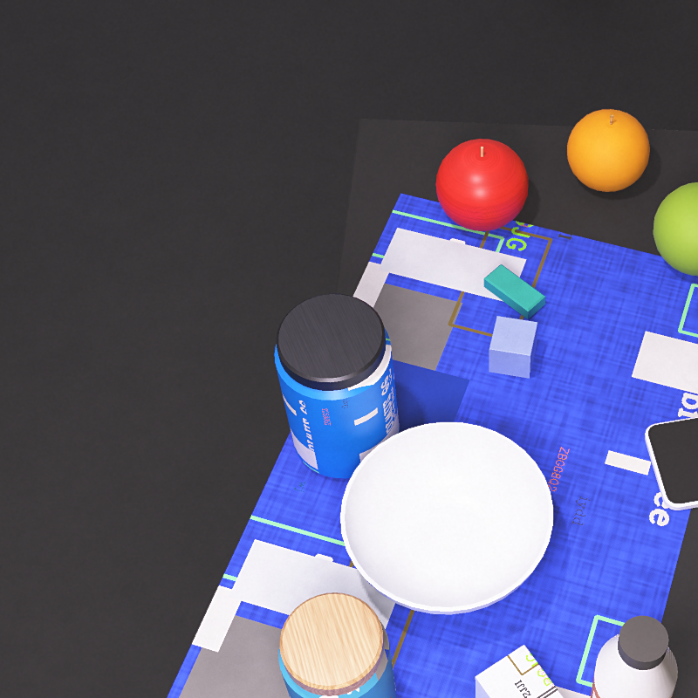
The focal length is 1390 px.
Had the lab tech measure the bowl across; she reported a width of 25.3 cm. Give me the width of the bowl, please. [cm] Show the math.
Actual size ≈ 25.3 cm (given)
There's nothing to calculate: the width is 25.3 cm.
